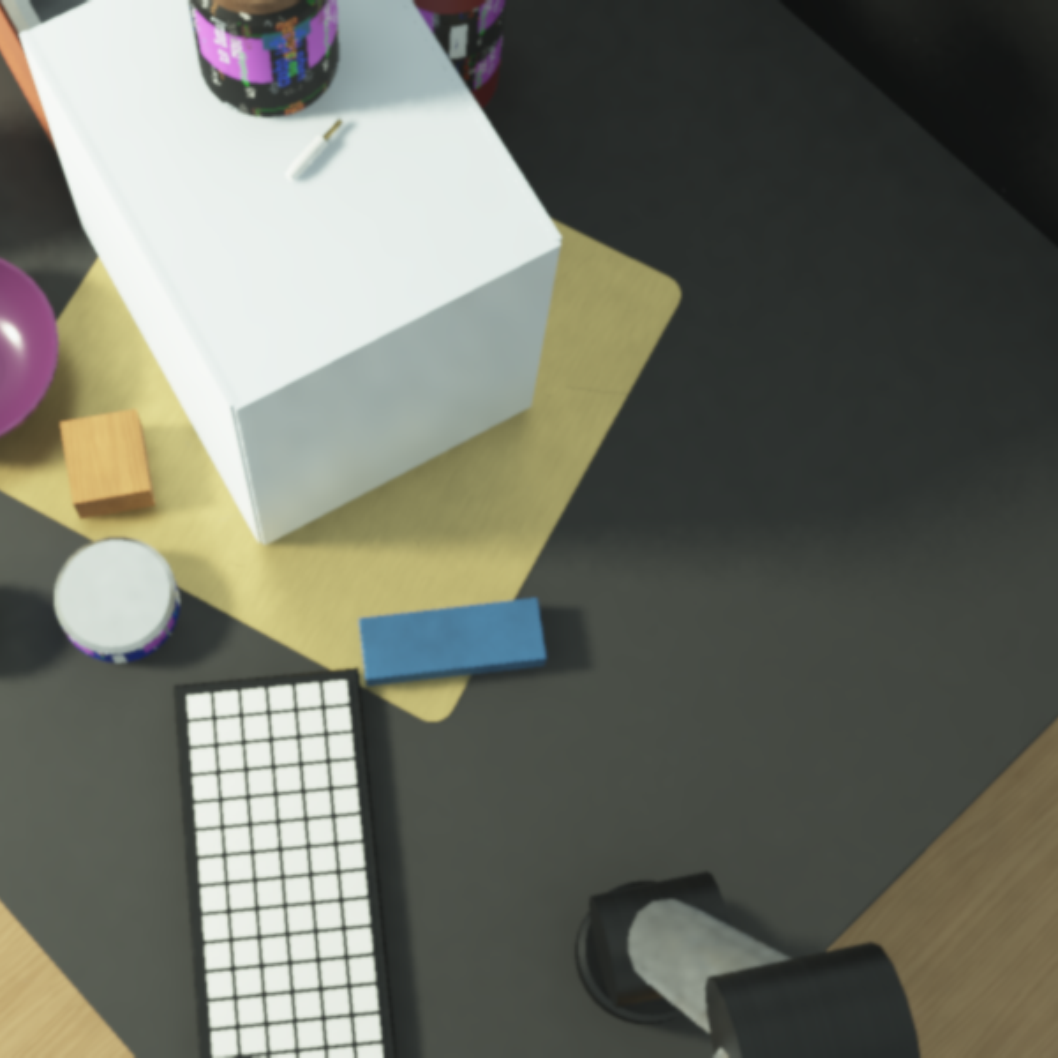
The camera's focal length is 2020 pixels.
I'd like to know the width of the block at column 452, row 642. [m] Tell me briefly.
0.05 metres, roughly.
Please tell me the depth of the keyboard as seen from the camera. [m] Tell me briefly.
1.37 metres, roughly.
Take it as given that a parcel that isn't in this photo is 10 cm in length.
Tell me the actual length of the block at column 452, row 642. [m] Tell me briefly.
Around 0.13 metres long.
